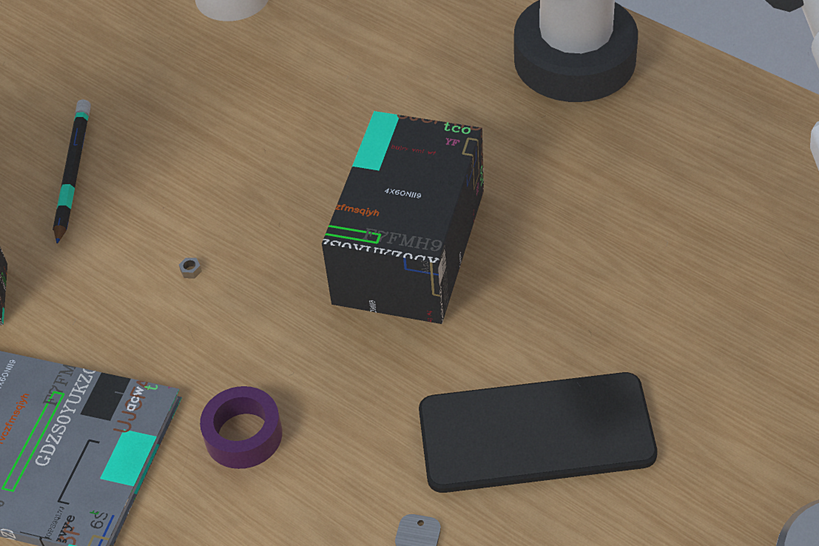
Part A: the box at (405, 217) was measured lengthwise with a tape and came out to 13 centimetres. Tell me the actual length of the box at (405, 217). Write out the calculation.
Physical span: about 13.0 cm (given)
Answer: 13.0 cm
